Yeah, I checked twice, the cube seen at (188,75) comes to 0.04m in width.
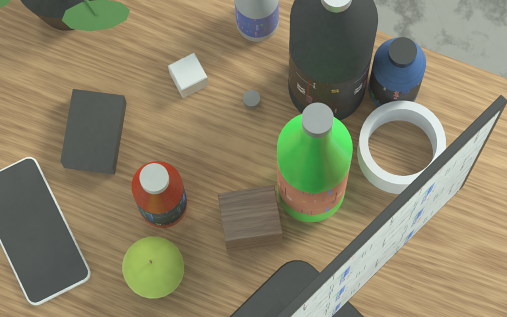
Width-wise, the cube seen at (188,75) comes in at 0.04m.
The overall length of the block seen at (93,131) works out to 0.1m.
